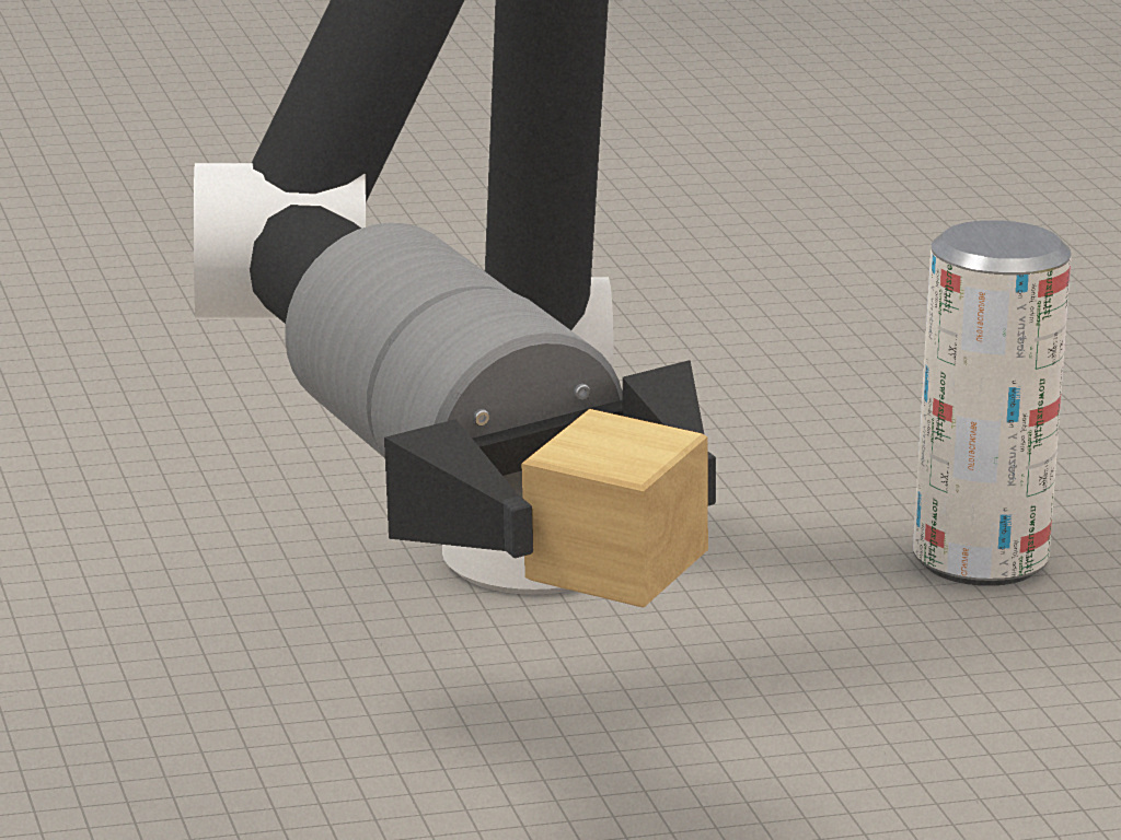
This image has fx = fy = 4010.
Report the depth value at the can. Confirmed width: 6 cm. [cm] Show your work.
Real size ≈ 6.0 cm (your figure)
Edge pixels: (922, 398), (1058, 408)
Size in the image = sqrt((1058 - 922)^2 + (408 - 398)^2) = 136 px
Depth = focal length * real size / size in the image = 4010 * 6.0 / 136 = 176.9 cm
